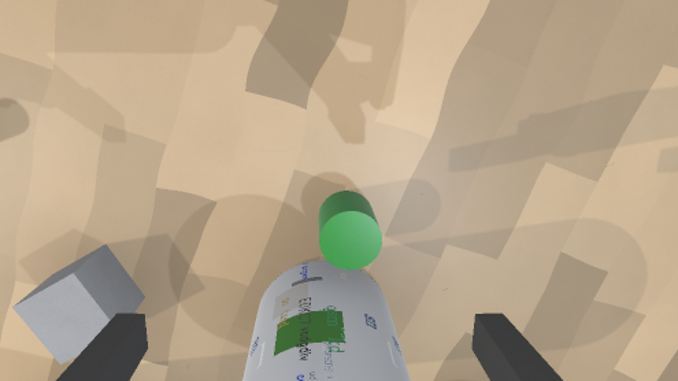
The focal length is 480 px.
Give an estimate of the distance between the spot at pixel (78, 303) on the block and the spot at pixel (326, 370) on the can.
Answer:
11.9 centimetres.
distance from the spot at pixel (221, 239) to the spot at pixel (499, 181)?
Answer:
13.4 centimetres.
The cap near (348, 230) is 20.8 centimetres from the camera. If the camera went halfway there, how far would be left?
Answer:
10.4 centimetres.
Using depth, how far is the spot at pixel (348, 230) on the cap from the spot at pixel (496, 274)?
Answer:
9.5 centimetres.
